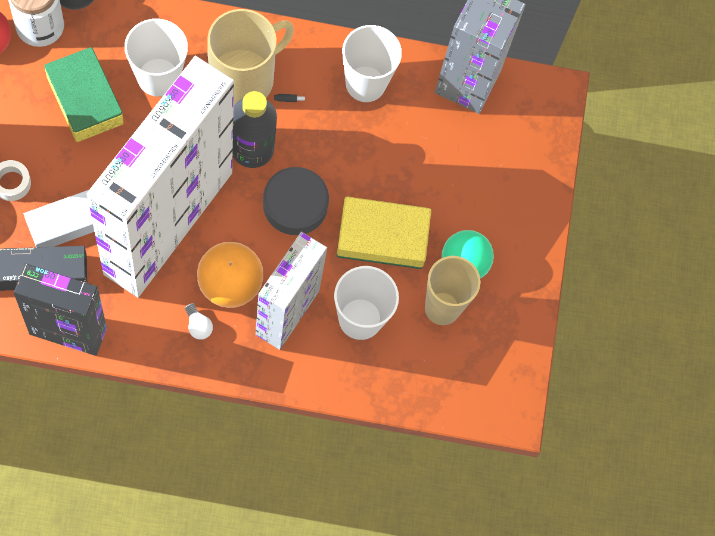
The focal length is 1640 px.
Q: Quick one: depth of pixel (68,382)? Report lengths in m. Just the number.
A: 2.68
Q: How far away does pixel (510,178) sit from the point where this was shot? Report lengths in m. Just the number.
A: 2.19
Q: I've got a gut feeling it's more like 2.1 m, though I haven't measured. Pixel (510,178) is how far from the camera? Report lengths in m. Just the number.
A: 2.19
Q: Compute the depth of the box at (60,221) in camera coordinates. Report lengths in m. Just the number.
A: 2.09
